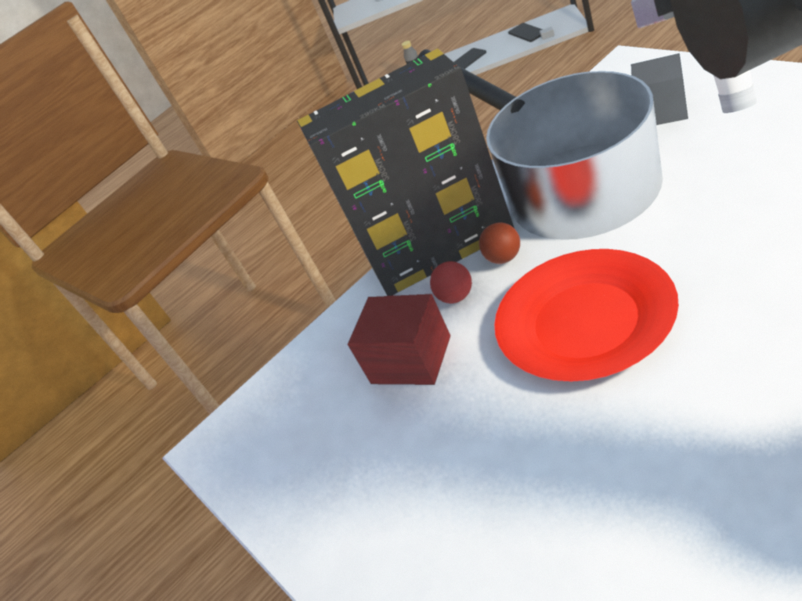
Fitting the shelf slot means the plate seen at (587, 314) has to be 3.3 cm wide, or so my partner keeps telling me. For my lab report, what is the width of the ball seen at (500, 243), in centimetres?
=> 4
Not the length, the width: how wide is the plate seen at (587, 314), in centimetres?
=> 16.4
